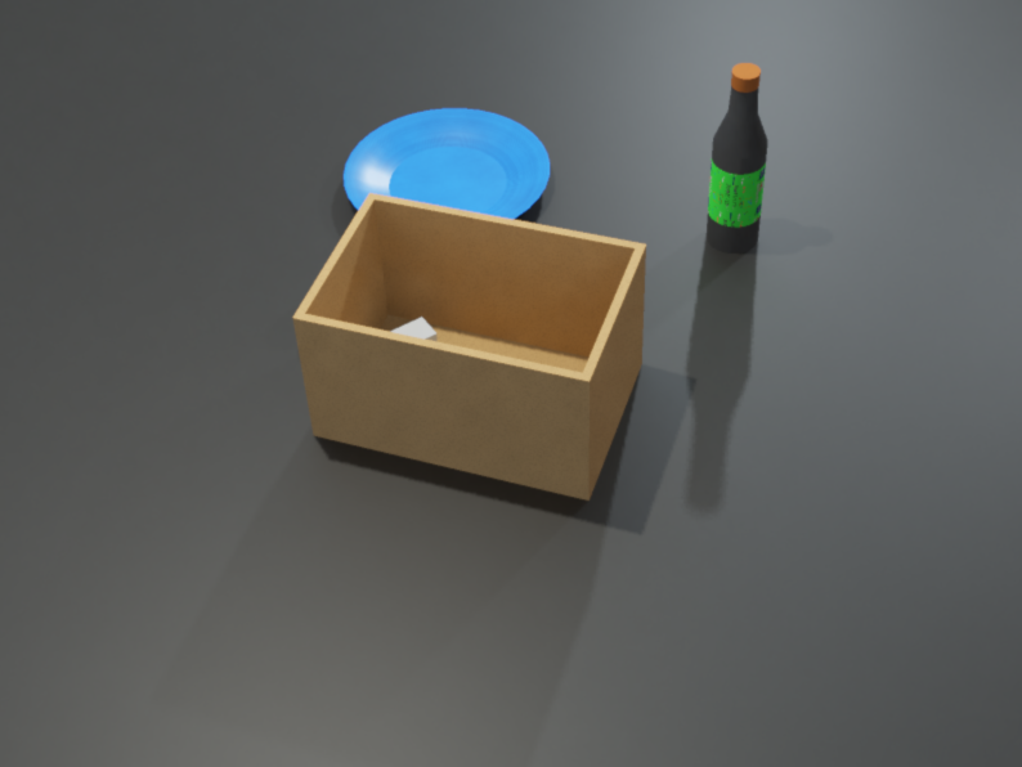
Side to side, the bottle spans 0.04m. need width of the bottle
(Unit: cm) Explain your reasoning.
Actual size ~ 4.0 cm (from the question)
Answer: 4.0 cm
